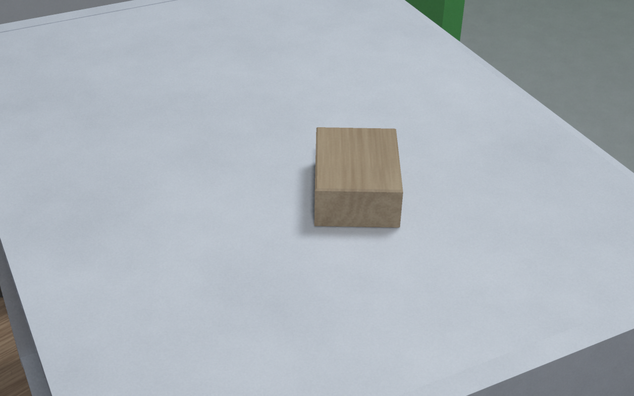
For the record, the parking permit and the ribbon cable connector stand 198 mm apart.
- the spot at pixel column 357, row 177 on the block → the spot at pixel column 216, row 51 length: 156 mm
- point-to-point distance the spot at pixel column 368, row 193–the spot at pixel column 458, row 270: 45 mm
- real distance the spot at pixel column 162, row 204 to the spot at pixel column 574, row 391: 174 mm
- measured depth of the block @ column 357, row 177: 347 mm
